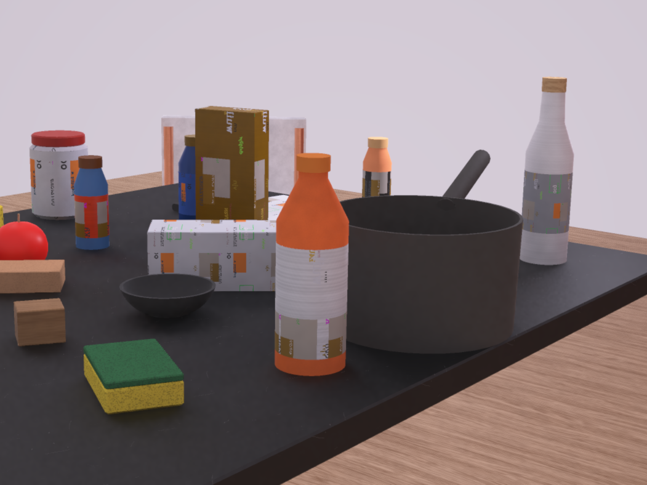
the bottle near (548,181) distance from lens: 136.5 centimeters
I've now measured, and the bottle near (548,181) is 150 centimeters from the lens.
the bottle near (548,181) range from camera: 150 centimeters
